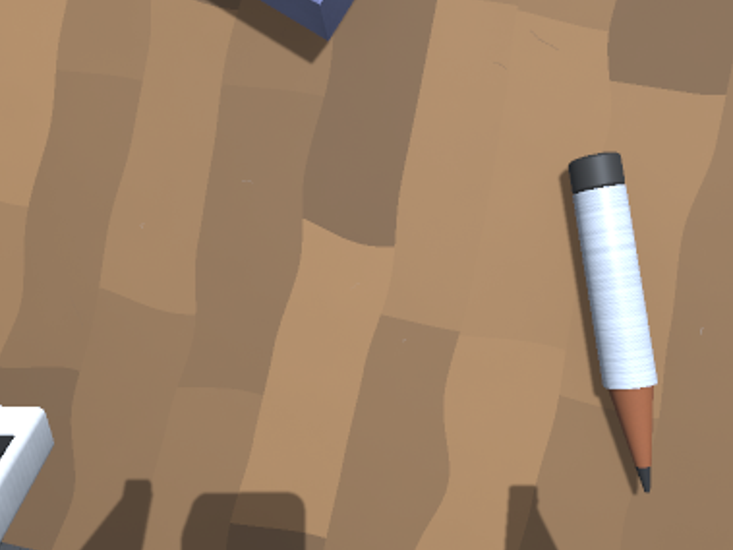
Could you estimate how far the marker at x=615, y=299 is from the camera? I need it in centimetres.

20.4cm.

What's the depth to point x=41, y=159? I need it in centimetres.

22.7cm.

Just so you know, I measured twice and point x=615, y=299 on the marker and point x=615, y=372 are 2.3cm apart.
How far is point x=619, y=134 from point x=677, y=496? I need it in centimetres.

12.1cm.

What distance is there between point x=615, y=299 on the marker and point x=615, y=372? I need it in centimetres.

2.3cm.

